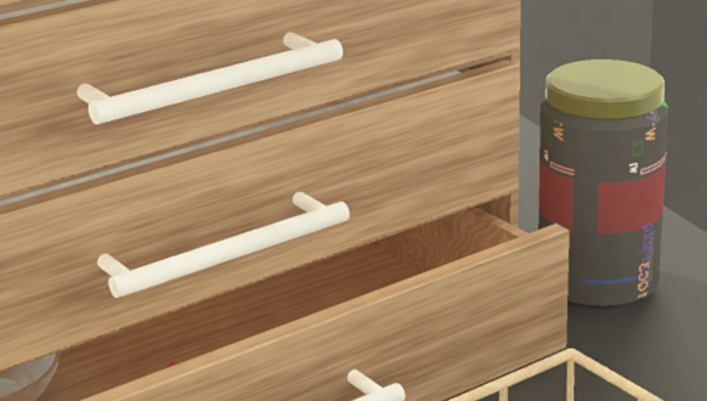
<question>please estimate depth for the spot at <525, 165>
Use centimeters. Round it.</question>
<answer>Around 125 centimetres.</answer>
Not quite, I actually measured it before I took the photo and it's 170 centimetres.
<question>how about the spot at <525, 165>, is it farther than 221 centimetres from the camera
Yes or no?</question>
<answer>No</answer>
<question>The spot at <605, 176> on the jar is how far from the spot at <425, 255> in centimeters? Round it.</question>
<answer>I get 20 centimetres.</answer>
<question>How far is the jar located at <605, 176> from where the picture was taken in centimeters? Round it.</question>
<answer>The depth is 133 centimetres.</answer>
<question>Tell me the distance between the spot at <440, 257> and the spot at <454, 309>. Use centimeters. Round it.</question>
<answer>I get 20 centimetres.</answer>
